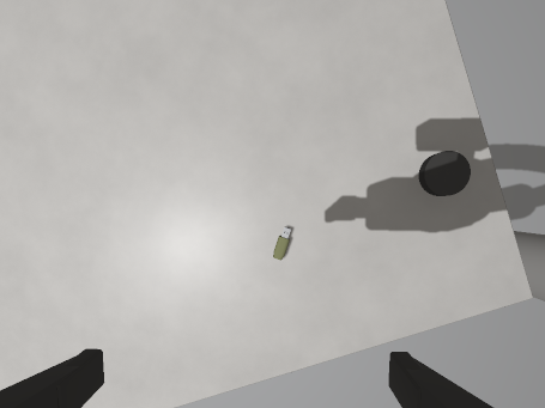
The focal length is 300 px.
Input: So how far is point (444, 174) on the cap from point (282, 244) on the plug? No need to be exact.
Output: 0.19 metres
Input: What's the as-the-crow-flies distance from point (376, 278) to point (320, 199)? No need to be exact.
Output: 0.12 metres
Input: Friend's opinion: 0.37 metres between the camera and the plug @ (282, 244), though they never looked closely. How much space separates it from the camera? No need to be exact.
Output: 0.34 metres
